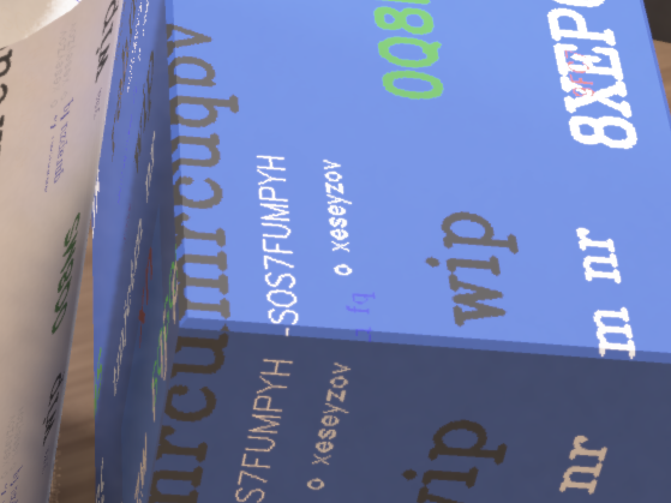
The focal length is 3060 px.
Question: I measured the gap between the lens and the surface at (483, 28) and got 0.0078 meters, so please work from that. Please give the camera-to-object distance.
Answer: Roughly 0.364 meters. The 0.0078 meters figure must have the wrong number or unit.

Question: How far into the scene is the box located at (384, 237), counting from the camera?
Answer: 0.332 meters

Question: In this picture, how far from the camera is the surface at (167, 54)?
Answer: 0.352 meters

